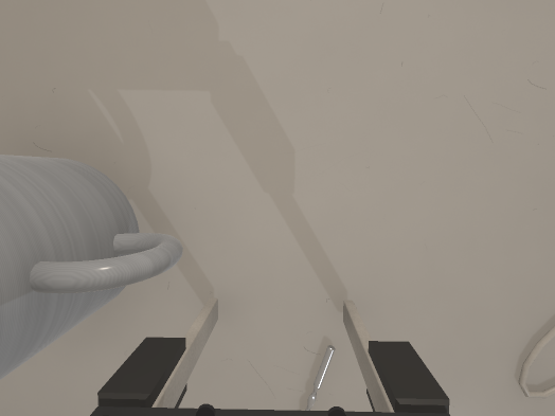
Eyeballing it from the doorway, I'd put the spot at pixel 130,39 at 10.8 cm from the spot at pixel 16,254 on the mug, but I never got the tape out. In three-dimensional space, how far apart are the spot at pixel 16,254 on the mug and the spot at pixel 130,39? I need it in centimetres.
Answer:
I'd say 11.7 cm.
